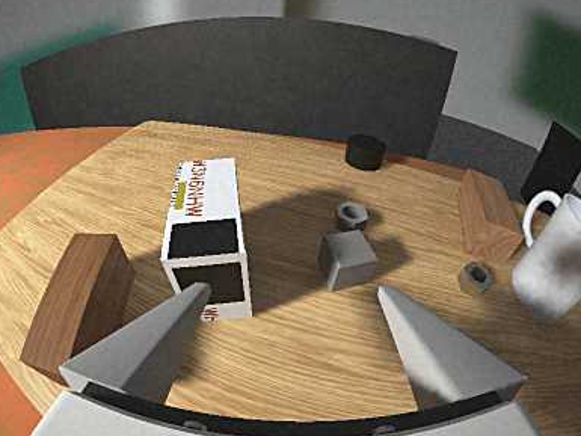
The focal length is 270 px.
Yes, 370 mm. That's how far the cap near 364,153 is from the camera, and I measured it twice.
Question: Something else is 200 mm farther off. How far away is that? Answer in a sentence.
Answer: It works out to 570 mm.

